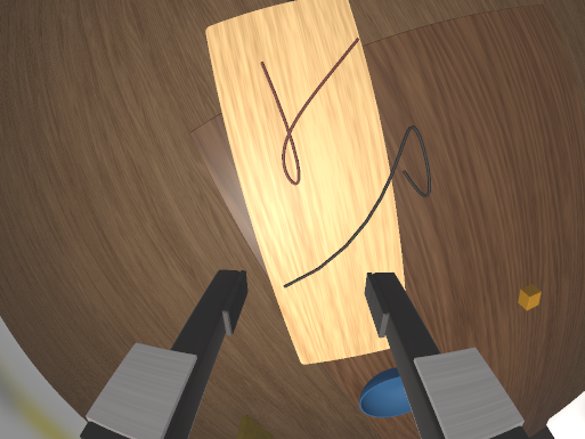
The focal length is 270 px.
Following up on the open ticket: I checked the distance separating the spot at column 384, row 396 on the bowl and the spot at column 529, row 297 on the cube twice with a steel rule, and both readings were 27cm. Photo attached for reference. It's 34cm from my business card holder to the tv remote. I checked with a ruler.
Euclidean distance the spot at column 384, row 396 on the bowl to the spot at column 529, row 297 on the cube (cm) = 27
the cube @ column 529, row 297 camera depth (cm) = 26
